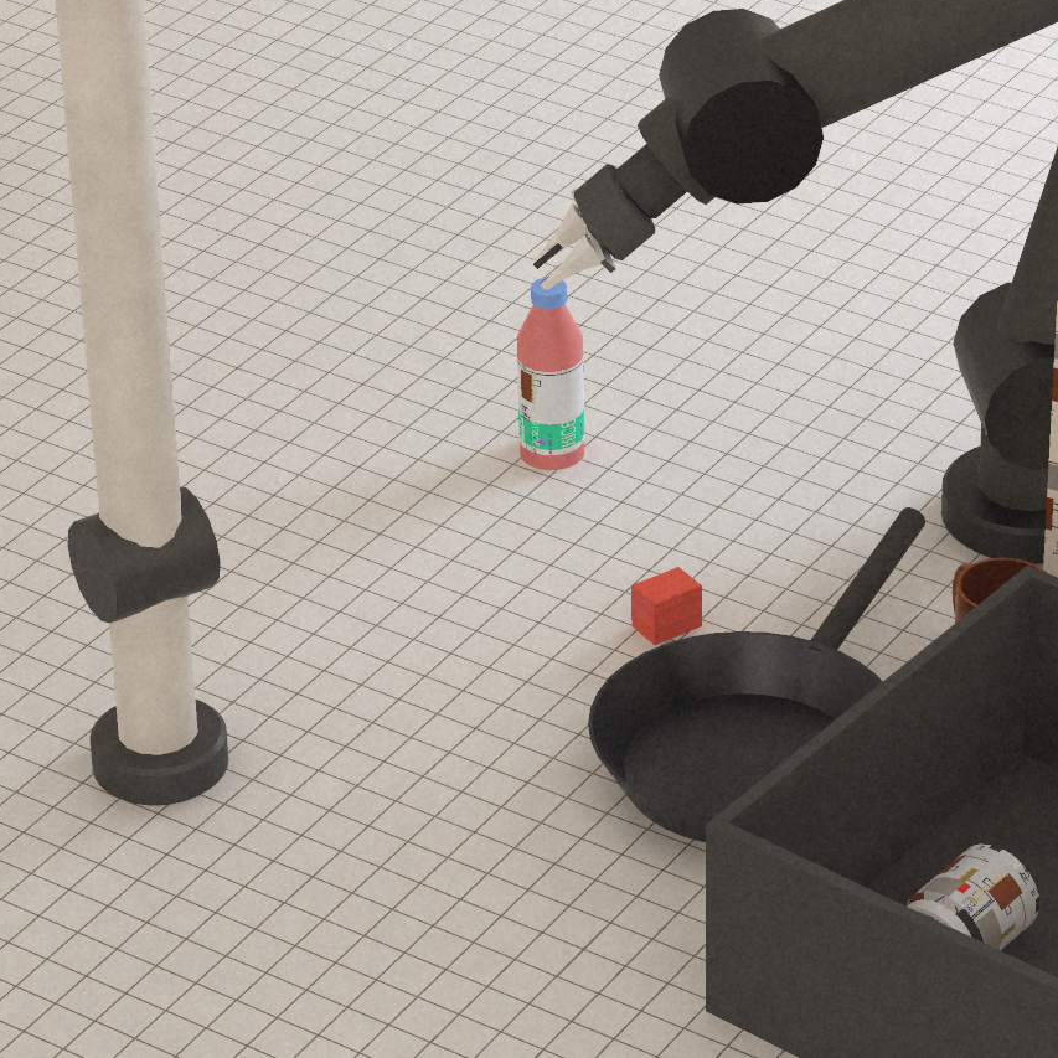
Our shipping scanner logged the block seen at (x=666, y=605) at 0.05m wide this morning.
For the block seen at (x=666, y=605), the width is 0.05m.
